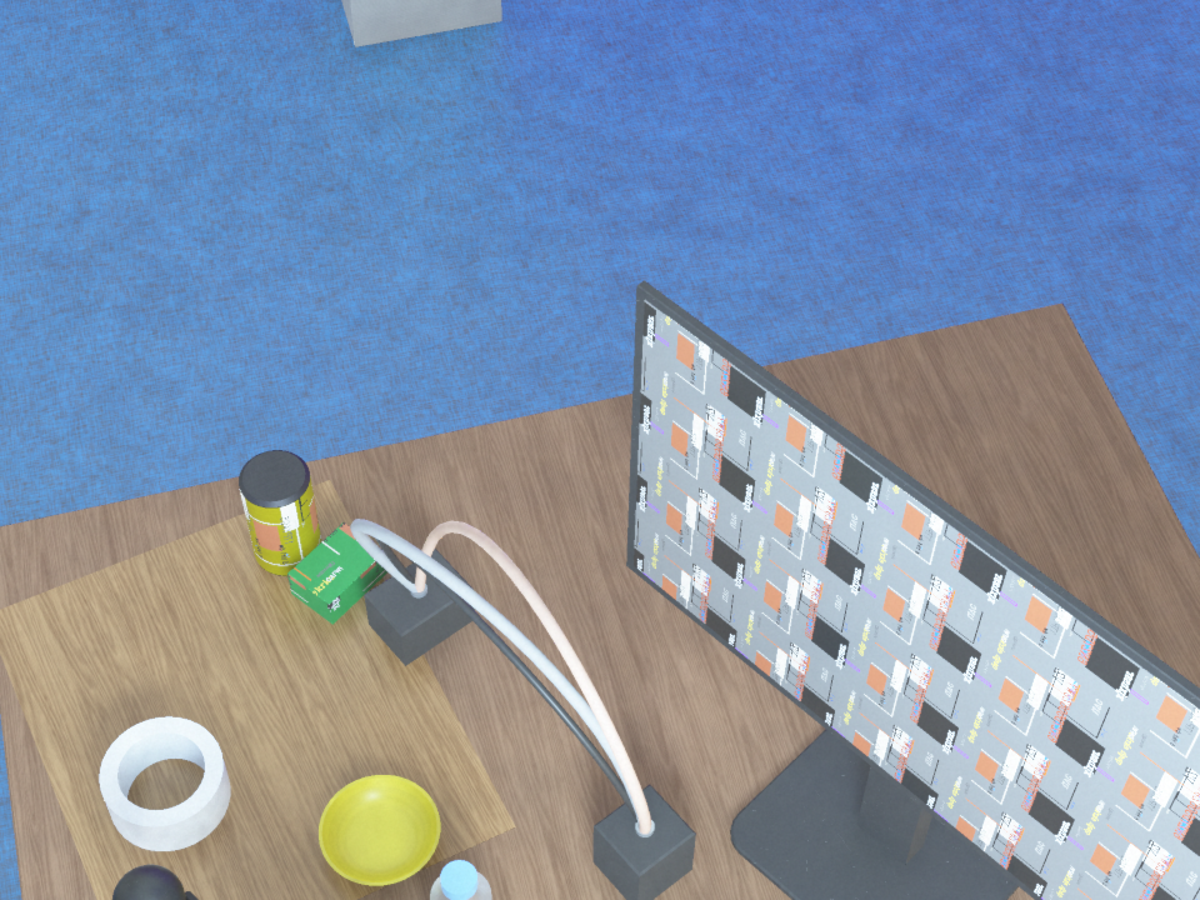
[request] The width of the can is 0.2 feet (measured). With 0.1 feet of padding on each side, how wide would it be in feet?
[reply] 0.4 feet.
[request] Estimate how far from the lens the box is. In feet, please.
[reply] 6 feet.
